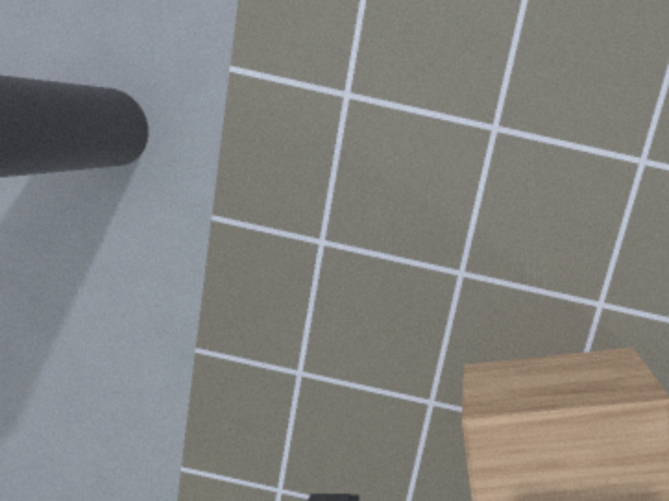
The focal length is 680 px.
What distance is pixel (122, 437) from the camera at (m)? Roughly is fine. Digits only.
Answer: 0.95
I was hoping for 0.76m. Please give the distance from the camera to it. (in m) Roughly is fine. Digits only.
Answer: 0.95
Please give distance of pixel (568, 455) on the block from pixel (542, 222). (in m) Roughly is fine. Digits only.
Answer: 0.06
